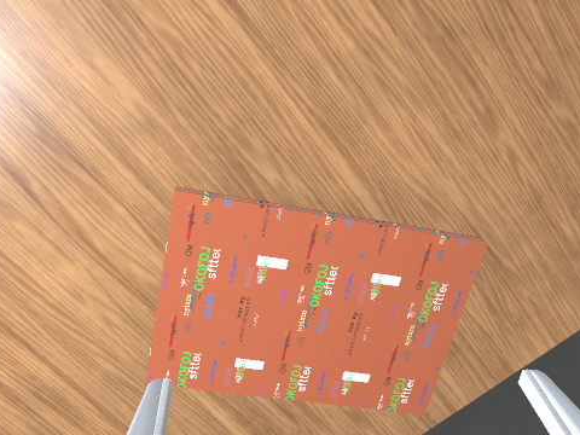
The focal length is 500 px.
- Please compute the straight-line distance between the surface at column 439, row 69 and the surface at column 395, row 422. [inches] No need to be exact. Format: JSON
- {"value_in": 12}
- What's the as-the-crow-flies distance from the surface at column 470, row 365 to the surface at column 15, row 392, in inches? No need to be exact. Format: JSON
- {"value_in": 15}
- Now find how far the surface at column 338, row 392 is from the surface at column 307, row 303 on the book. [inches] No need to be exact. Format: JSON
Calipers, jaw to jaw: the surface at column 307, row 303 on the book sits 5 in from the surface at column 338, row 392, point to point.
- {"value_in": 5}
